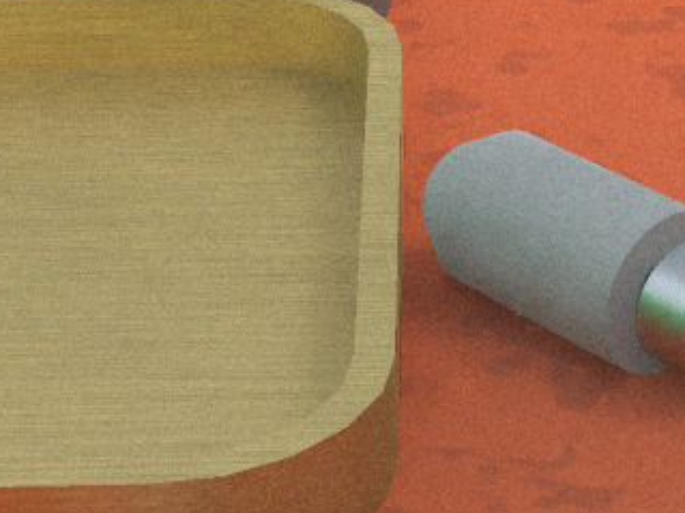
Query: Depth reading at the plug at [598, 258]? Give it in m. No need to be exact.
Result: 0.34
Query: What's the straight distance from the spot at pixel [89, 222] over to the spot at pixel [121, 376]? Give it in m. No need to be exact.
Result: 0.05
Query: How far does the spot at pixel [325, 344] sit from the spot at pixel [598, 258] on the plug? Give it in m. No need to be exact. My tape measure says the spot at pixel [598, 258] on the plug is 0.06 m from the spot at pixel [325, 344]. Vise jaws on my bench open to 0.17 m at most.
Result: 0.06
